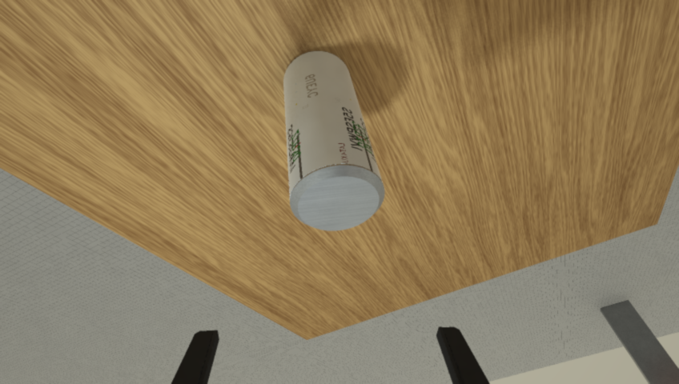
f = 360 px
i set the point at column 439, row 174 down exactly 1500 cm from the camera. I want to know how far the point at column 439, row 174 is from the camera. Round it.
About 39 cm, going by the photo. Is 1500 cm a typo?
